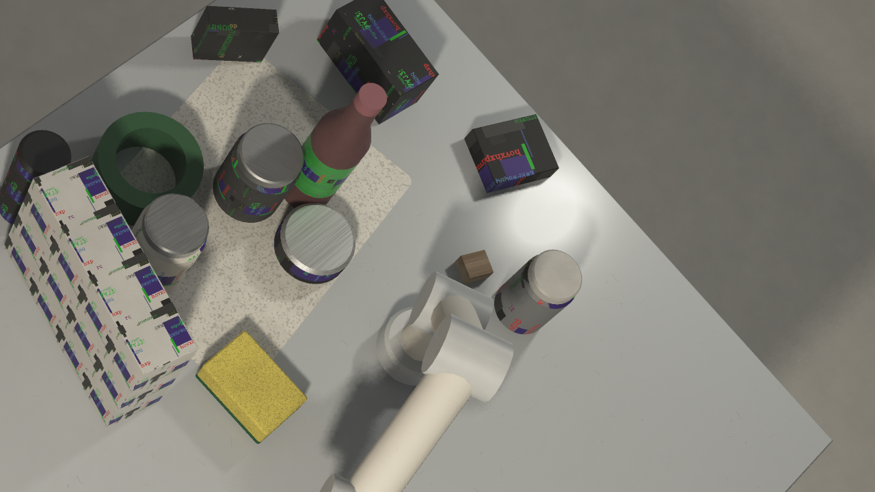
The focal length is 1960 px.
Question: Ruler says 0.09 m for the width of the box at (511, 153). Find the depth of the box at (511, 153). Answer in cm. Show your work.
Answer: Real span: about 9.0 cm (your figure)
Edge pixels: (474, 162), (548, 143)
Span in the image = sqrt((548 - 474)^2 + (162 - 143)^2) = 76 px
Depth = focal length * real span / span in the image = 1960 * 9.0 / 76 = 232.1 cm
